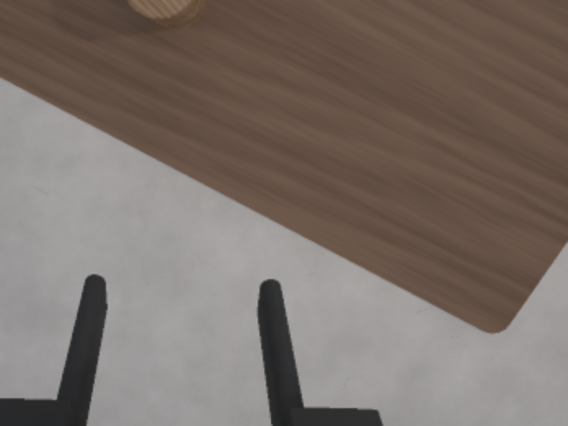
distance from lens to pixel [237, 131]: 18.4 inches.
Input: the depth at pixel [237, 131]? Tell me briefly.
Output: It's 18.4 inches away.
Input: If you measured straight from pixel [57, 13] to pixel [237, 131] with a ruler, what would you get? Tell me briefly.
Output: I get 6.9 inches.
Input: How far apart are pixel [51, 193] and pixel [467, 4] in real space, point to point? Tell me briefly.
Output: 14.3 inches
